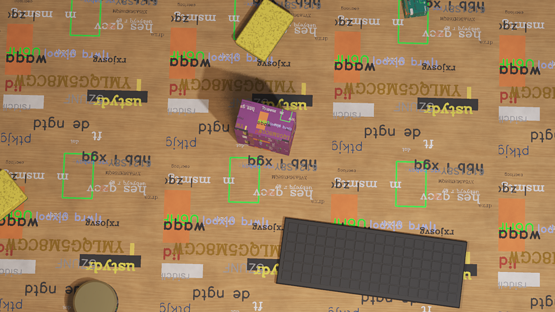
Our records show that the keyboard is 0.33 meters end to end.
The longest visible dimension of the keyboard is 0.33 meters.
